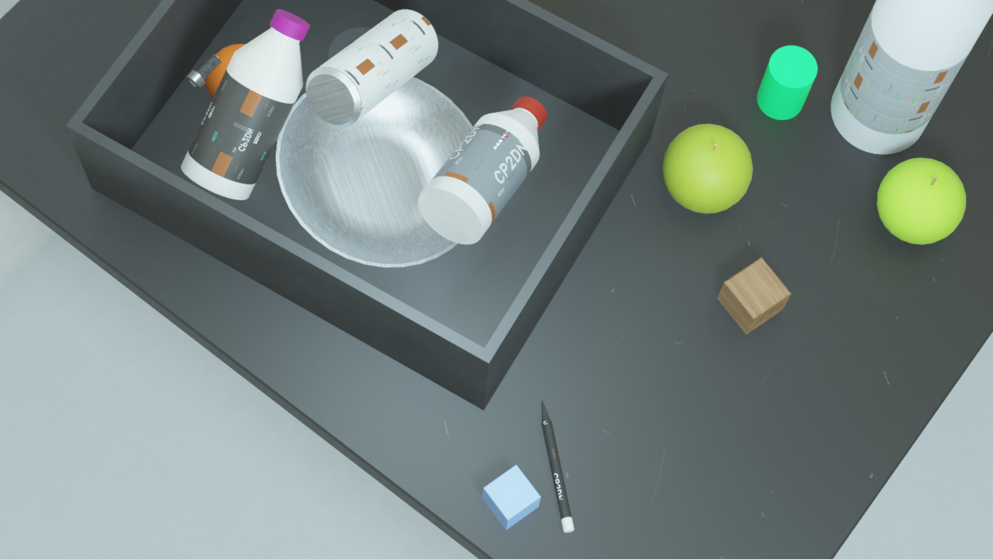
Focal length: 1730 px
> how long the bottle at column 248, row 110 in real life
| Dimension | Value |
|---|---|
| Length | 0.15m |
0.15m
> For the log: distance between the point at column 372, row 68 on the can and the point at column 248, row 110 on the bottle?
About 0.1m
